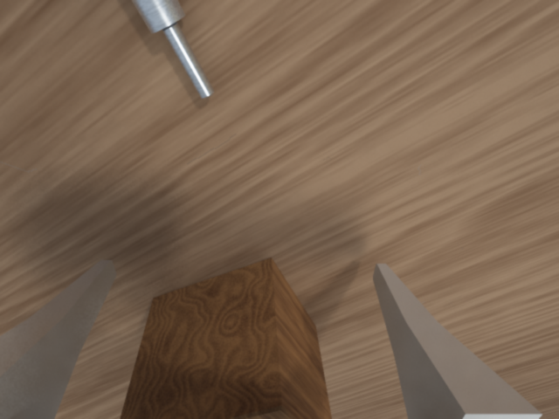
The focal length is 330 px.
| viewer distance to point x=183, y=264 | 5.2 inches |
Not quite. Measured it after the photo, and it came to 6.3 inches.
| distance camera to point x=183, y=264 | 6.3 inches |
